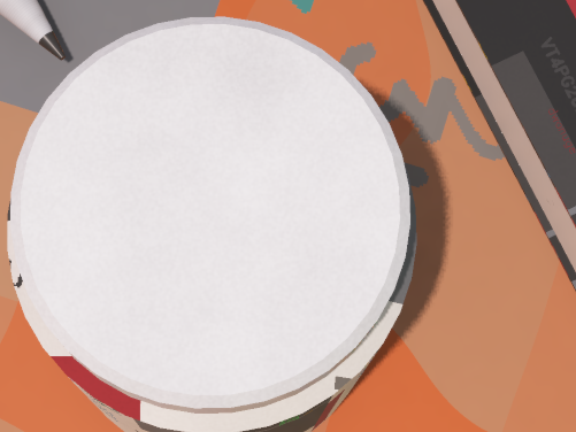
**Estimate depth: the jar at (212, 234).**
Somewhere near 28.4 cm.

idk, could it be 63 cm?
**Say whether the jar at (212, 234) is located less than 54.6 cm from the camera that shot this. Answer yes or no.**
yes

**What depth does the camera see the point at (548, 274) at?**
Maybe 41.1 cm.

